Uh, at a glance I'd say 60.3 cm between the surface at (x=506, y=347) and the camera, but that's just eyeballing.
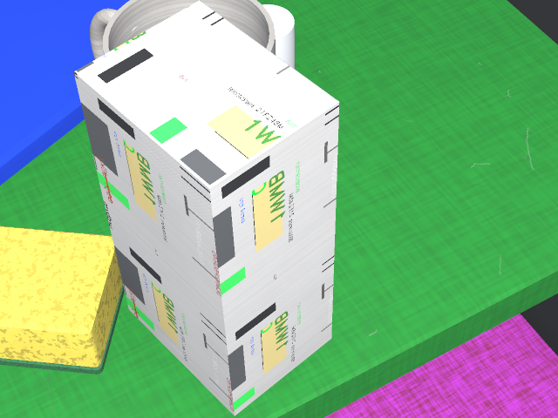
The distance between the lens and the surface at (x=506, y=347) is 124.3 cm.
